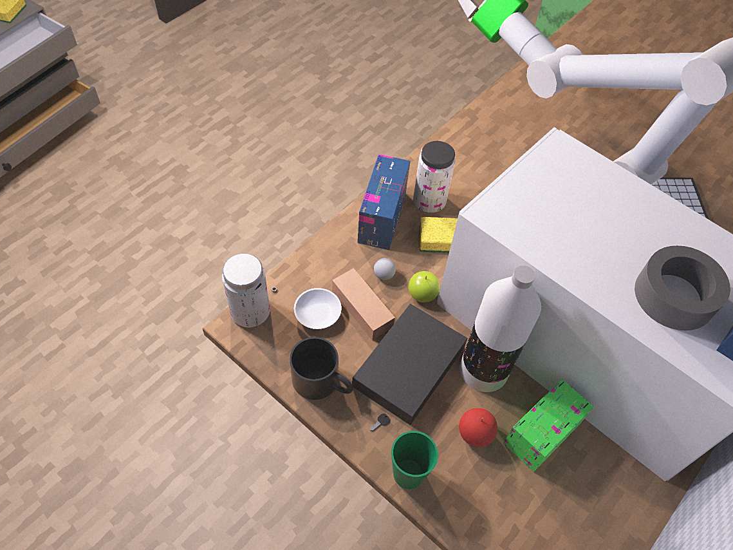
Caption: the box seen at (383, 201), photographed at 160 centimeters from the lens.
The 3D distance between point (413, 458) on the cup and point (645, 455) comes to 46 centimeters.
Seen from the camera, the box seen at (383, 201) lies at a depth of 160 centimeters.
